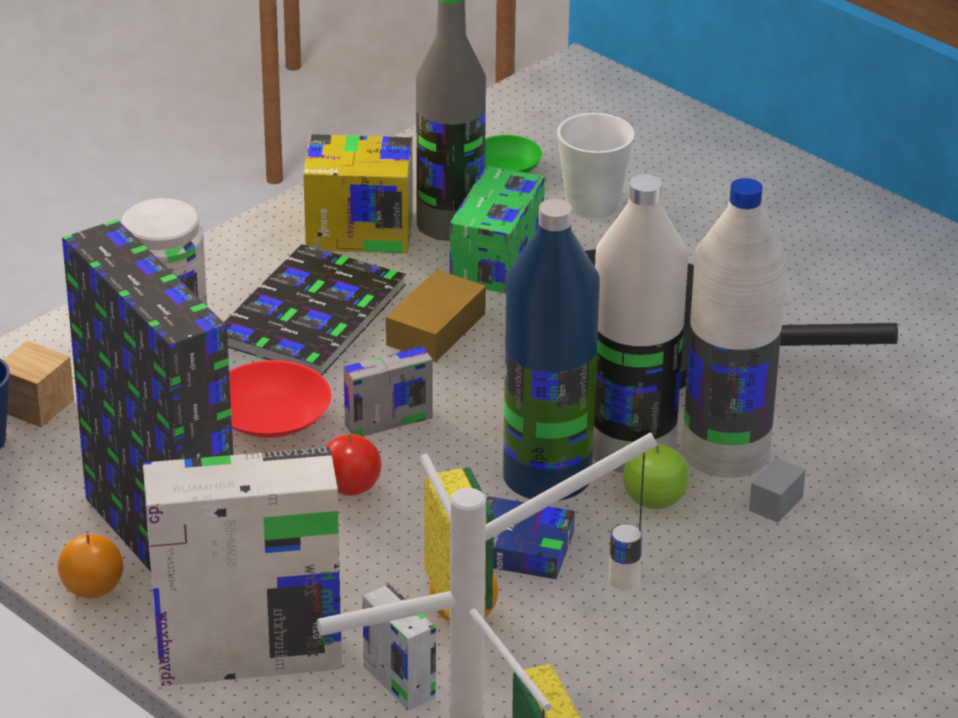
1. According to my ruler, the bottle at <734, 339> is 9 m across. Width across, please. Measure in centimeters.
Roughly 9 cm. The 9 m figure must have the wrong number or unit.
